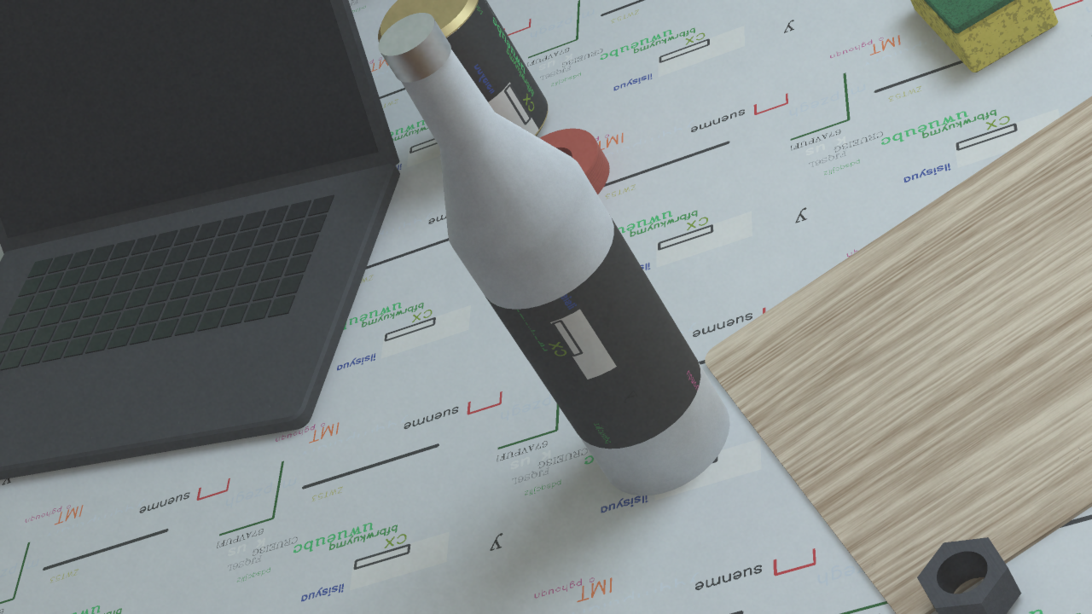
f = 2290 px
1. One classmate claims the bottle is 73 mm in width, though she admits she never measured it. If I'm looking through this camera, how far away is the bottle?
1133 mm
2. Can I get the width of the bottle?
74 mm
